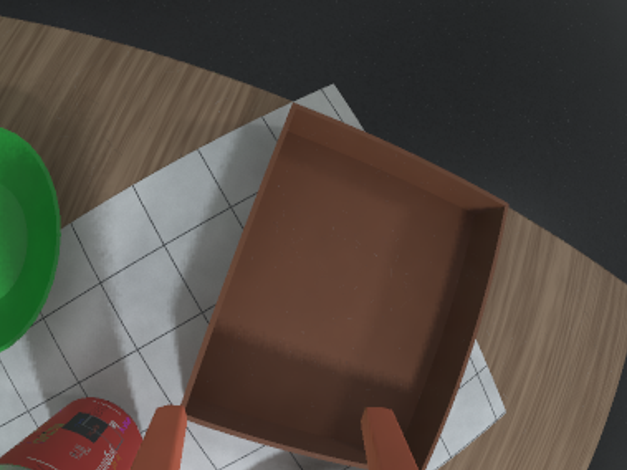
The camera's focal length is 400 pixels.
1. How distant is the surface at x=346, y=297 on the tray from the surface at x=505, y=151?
49.1 inches
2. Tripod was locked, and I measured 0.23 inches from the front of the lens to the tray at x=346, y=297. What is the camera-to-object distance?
0.23 inches can't be right. It looks like about 10.5 inches.
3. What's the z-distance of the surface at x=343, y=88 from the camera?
45.6 inches
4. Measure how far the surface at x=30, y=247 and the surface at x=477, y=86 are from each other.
56.1 inches
